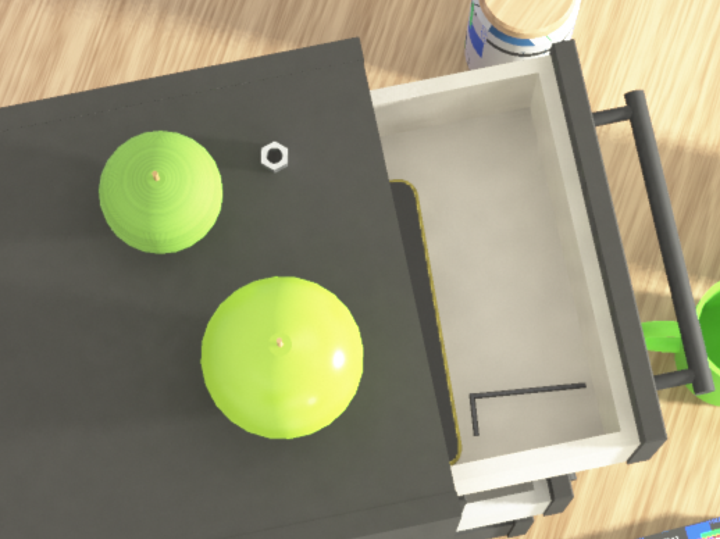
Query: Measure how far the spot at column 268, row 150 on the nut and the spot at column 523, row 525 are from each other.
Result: 393 mm.
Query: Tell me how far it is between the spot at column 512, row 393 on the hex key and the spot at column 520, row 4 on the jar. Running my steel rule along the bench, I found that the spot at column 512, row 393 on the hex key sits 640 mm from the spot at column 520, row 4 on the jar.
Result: 640 mm.
